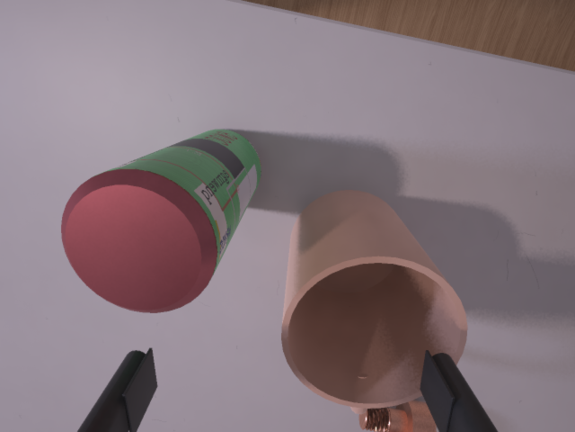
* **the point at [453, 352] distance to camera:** 15.9 cm
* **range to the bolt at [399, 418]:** 27.8 cm
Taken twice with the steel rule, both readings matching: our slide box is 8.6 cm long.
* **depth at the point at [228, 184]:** 14.6 cm
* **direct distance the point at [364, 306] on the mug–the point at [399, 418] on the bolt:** 11.1 cm
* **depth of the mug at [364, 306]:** 24.3 cm
